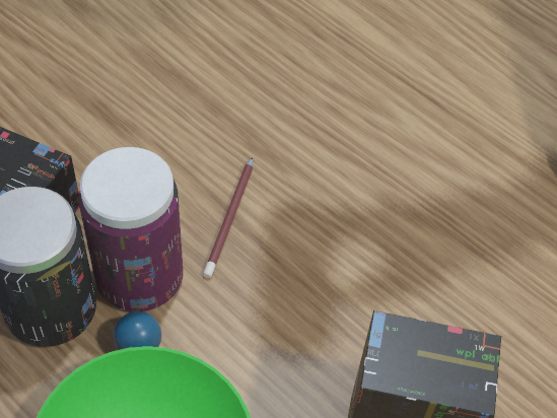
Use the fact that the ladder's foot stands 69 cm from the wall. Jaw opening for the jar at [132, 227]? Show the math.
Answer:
Distance from the camera ~ 81.6 cm
Opposite edges: (86, 239), (178, 219)
Apparent size = sqrt((178 - 86)**2 + (239 - 219)**2) = 94 px
Focal length ~ 970 px
Actual size = distance from the camera * apparent size / focal length = 81.6 * 94 / 970 = 7.9 cm
